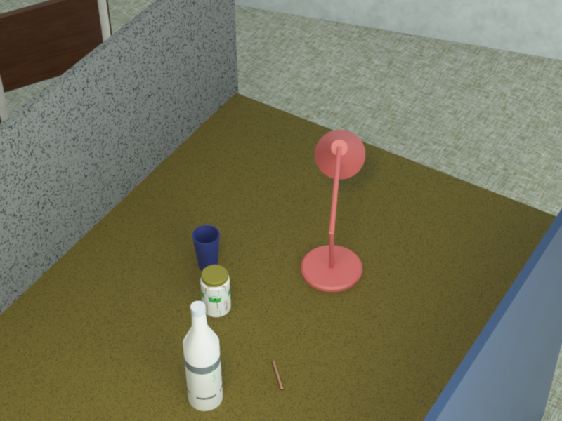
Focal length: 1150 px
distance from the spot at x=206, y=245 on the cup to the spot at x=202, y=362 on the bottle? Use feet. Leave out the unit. 1.3
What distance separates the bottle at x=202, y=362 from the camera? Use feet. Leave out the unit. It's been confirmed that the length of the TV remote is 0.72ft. 7.9
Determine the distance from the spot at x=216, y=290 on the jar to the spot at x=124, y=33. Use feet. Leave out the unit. 2.1
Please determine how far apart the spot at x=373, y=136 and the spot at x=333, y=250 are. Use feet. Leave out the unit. 5.8
